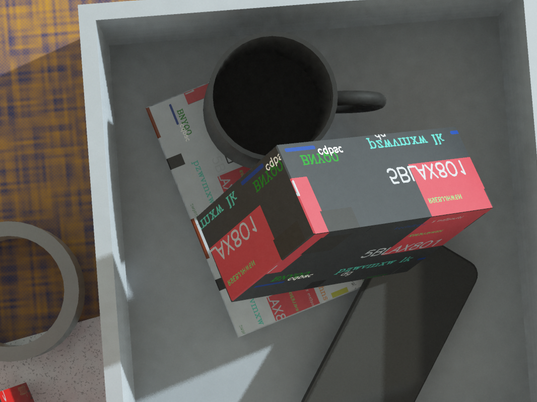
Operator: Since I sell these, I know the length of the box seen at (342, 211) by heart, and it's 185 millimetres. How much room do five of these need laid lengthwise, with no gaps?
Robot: 925 millimetres.
